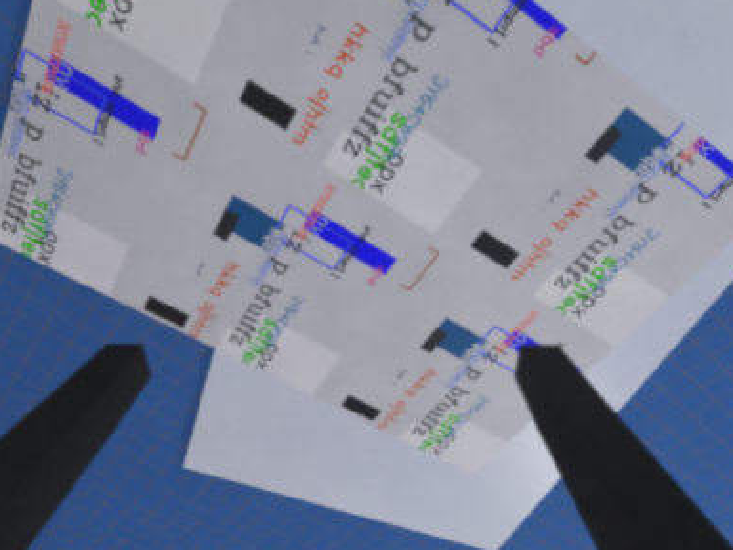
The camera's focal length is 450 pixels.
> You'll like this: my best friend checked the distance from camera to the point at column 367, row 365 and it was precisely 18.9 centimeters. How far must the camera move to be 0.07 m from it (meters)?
That comes to 0.119 m.
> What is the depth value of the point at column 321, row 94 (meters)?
That's 0.141 m.
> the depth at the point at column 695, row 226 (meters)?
That's 0.157 m.
